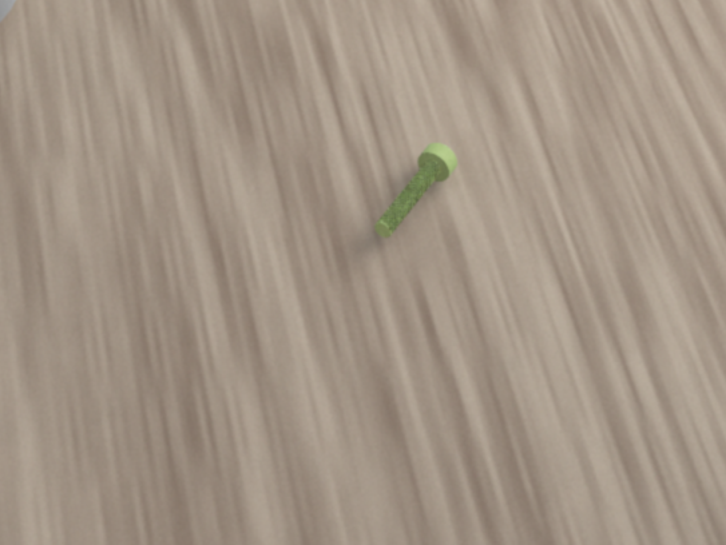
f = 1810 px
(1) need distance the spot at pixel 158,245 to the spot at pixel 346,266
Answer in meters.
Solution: 0.038m
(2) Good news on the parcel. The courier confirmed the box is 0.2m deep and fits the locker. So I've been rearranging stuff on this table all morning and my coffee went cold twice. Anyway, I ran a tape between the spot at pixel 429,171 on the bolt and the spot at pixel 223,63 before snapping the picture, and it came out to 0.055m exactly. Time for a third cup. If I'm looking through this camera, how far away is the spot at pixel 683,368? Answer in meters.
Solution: 0.355m
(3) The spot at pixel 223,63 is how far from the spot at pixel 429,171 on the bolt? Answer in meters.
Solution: 0.055m
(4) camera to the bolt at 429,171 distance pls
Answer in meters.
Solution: 0.375m
